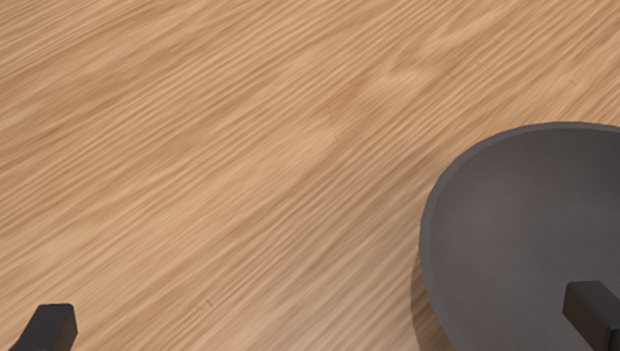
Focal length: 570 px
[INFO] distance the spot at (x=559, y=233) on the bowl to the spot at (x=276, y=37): 151 millimeters.
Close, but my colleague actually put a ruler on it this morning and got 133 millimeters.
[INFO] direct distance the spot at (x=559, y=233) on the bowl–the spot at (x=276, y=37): 133 millimeters.
